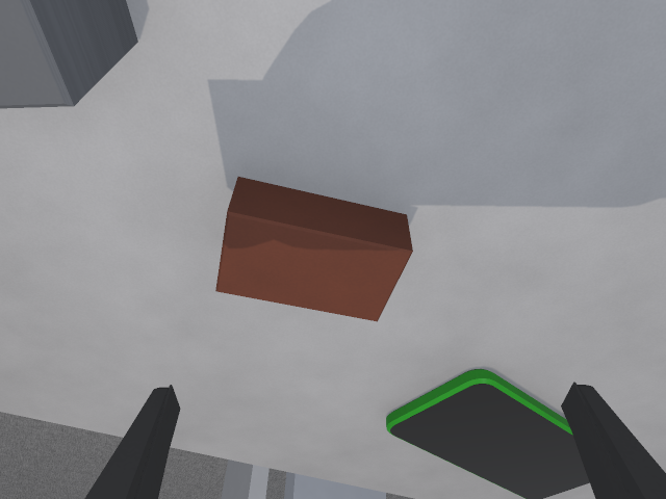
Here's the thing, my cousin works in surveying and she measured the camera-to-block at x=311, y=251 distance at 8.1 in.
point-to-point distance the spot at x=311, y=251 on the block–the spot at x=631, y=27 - 5.8 in
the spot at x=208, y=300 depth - 10.6 in
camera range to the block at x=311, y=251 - 8.1 in
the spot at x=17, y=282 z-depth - 10.3 in
